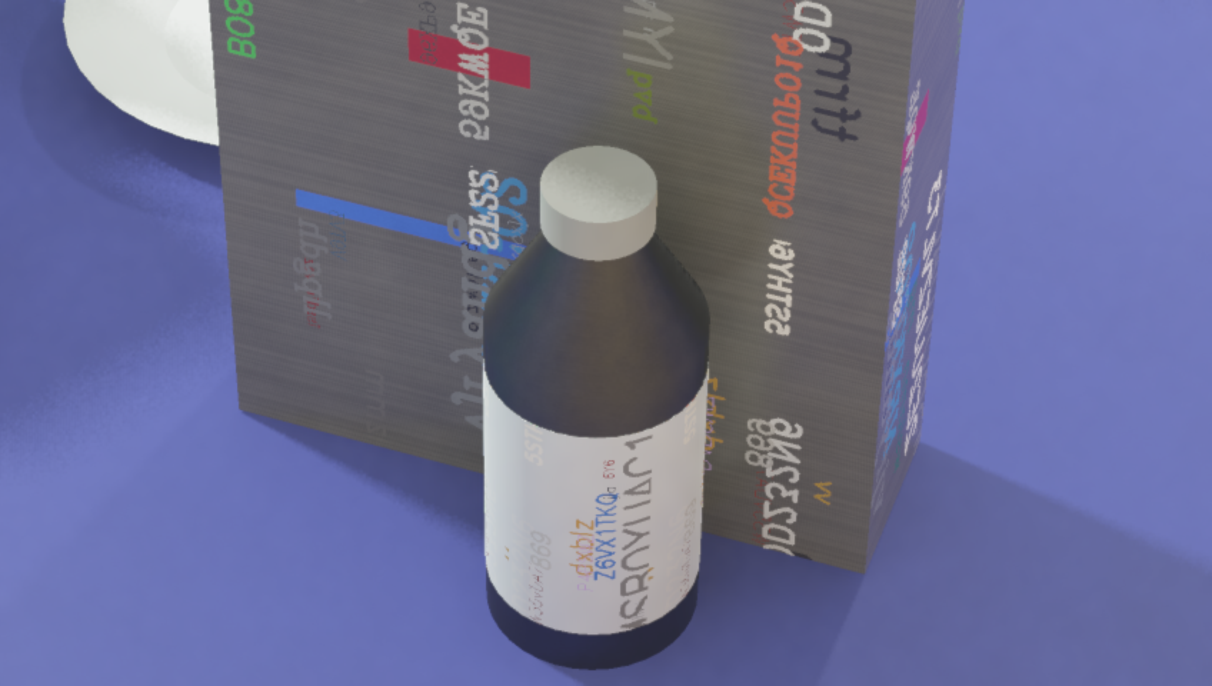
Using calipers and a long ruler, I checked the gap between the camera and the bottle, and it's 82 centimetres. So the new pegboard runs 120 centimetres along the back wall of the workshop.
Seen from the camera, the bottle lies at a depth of 82 centimetres.
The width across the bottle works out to 5 centimetres.
